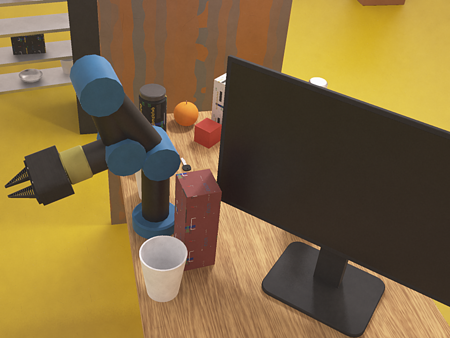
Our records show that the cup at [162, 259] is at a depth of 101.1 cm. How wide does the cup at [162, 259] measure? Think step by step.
Depth = 101.1 cm, as given
Endpoints: (141, 263), (182, 273)
Span in pixels = sqrt((182 - 141)**2 + (273 - 263)**2) = 42 px
Focal length ~ 570 px
Real span = depth * span in pixels / focal length = 101.1 * 42 / 570 = 7.4 cm
